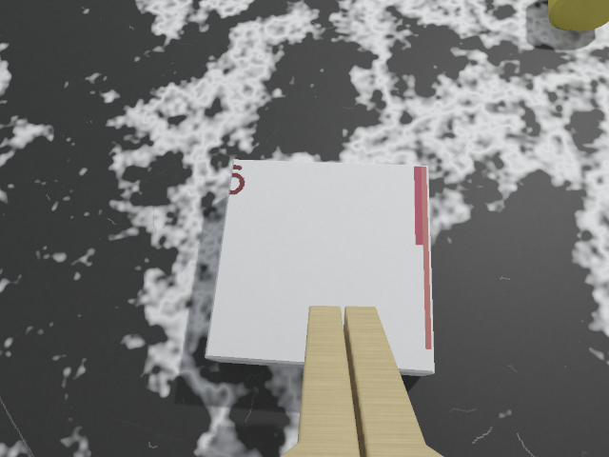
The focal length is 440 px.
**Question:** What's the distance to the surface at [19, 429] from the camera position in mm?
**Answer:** Roughly 161 millimeters.

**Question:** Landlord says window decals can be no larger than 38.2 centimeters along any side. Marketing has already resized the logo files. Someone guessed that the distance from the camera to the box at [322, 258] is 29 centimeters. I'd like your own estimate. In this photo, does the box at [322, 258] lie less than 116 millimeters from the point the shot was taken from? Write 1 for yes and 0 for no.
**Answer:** 0

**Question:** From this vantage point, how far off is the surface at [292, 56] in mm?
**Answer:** About 212 millimeters from the camera.

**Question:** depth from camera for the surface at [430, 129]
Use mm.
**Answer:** 193 millimeters.

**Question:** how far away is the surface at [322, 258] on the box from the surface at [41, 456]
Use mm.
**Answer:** It's about 122 millimeters.

